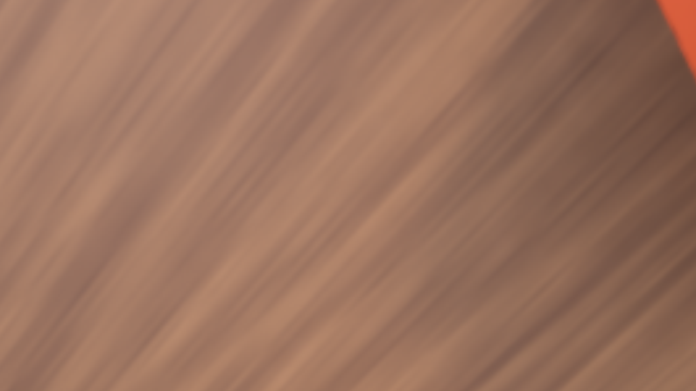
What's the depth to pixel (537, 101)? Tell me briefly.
Pixel (537, 101) sits about 18.9 cm away.
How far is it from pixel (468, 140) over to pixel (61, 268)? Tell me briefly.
Just about 7.5 cm.
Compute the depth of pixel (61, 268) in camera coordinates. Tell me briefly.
It's roughly 21.4 cm from the lens.
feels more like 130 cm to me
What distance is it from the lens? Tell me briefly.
About 21.4 cm.
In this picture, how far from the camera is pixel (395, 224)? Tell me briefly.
Maybe 20.3 cm.
